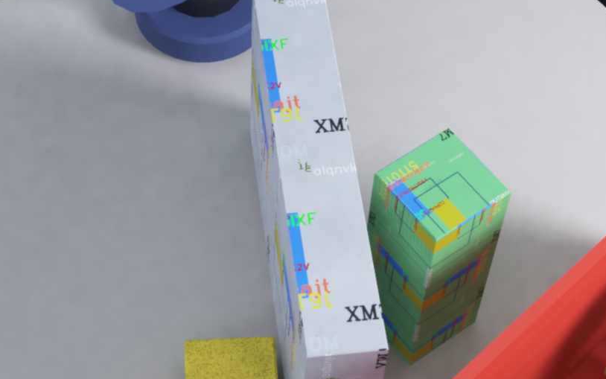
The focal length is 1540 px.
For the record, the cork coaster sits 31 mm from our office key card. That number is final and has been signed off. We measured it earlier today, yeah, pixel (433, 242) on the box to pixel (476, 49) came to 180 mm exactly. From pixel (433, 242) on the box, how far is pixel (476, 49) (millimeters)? 180
